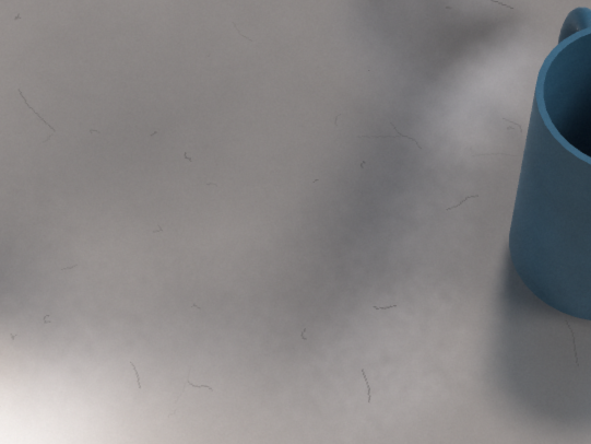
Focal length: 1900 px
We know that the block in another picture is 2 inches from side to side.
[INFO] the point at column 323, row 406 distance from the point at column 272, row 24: 8 inches
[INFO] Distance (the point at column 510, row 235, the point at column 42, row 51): 9 inches
